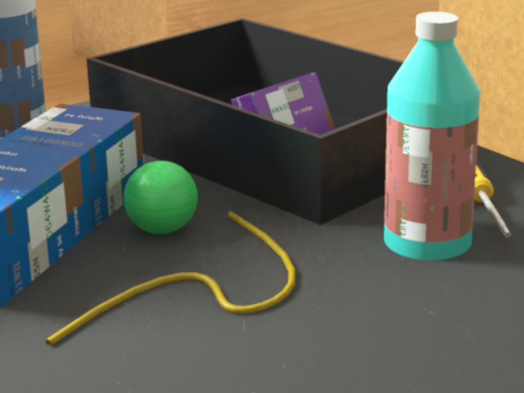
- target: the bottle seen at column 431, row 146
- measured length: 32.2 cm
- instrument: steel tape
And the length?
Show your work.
Physical size = 32.2 cm (given)
Answer: 32.2 cm
